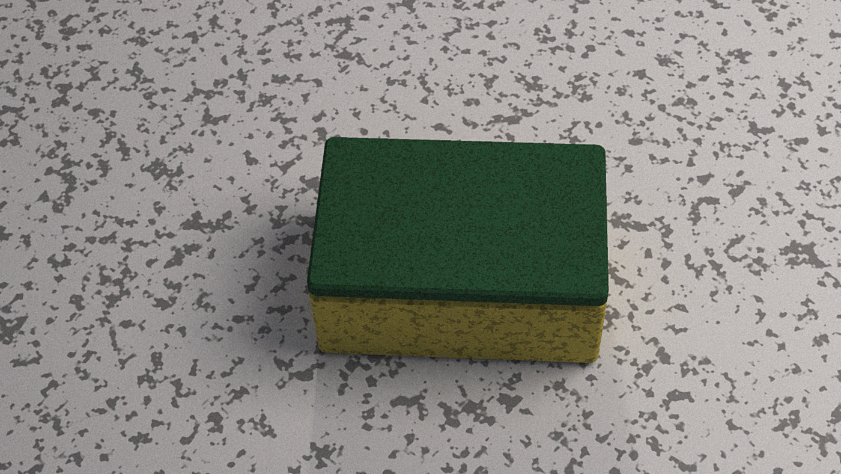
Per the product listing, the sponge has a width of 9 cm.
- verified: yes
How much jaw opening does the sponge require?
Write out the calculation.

Actual size = 9.0 cm, as given
Answer: 9.0 cm
